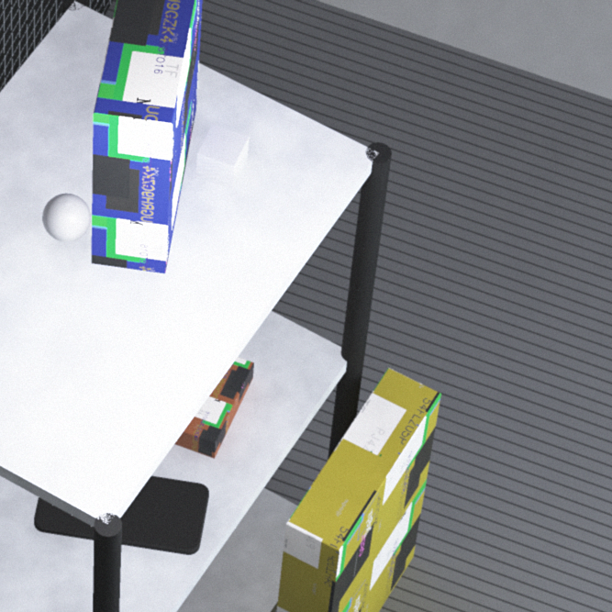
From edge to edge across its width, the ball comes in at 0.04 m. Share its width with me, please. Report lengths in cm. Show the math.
True size: about 4.0 cm (as stated)
So the width is 4.0 cm.
